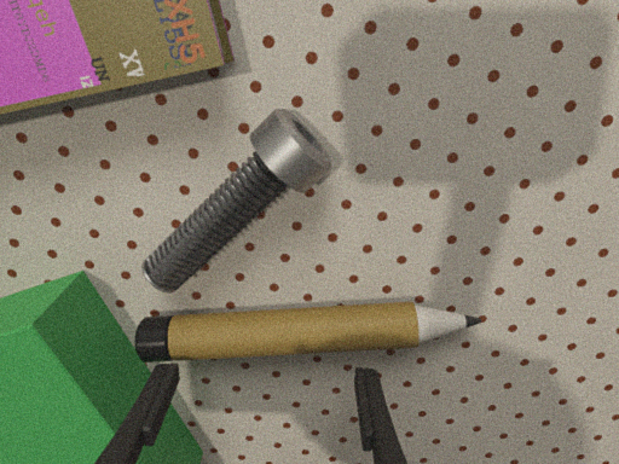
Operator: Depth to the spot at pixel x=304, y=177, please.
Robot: 9.6cm
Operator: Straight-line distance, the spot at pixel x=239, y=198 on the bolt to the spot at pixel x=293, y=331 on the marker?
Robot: 4.1cm
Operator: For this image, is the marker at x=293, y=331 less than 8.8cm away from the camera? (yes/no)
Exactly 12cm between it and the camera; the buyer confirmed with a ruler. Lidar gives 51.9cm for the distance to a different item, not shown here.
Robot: No
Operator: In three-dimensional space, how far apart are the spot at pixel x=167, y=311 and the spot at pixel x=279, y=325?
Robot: 3.6cm
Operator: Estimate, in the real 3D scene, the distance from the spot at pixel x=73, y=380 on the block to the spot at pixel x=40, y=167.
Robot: 5.5cm
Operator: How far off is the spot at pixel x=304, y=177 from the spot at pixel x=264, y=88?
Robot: 2.6cm
